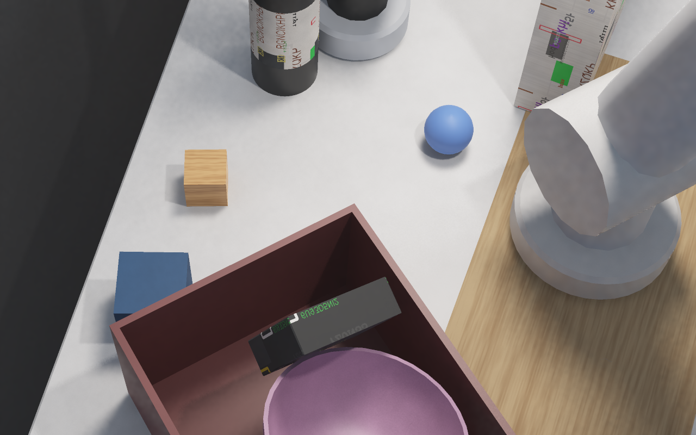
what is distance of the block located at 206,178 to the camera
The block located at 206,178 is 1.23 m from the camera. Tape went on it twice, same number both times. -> The camera is 1.23 m from the block located at 206,178.
